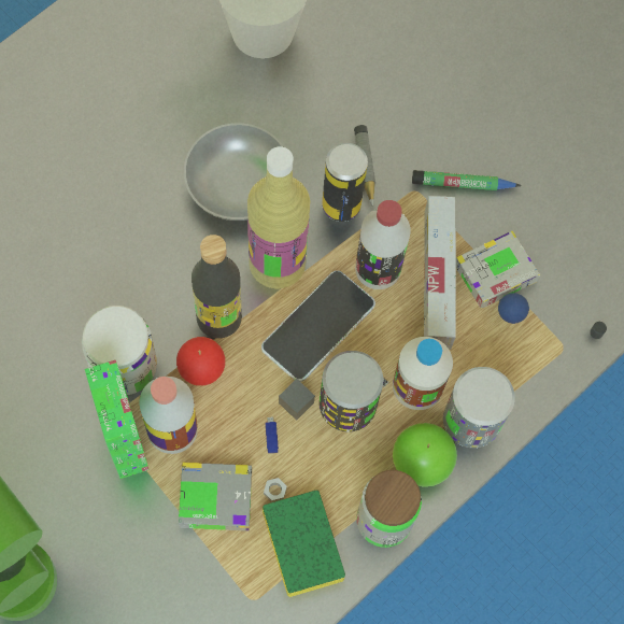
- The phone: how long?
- 0.15 metres
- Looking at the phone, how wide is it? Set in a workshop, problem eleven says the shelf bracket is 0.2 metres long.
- 0.07 metres
